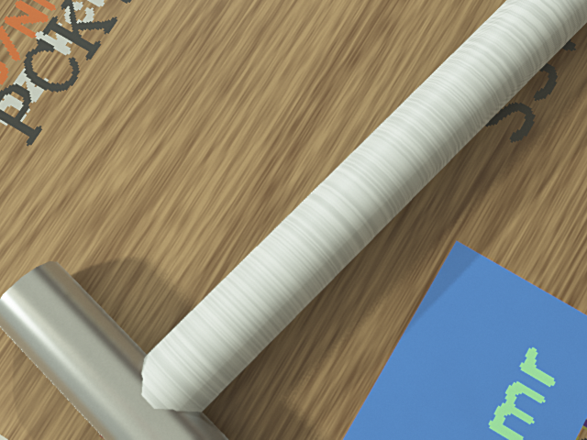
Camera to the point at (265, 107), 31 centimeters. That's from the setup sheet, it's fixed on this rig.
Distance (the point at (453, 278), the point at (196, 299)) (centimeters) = 9
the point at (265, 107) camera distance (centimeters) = 31
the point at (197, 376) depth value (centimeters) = 27
